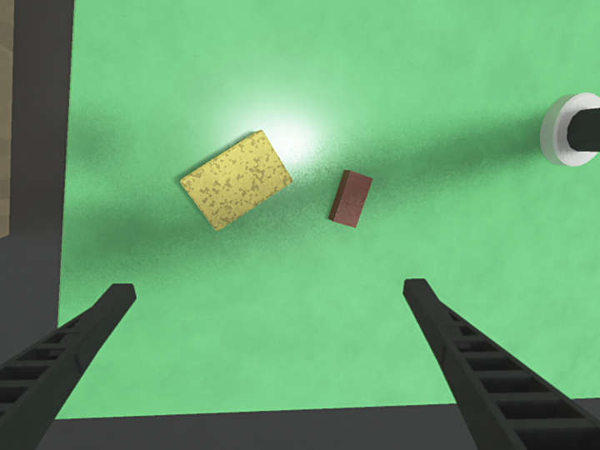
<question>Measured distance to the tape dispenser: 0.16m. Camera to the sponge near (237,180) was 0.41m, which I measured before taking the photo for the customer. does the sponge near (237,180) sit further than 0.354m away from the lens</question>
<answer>Yes</answer>
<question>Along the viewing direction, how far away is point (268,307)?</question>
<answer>About 0.508m</answer>
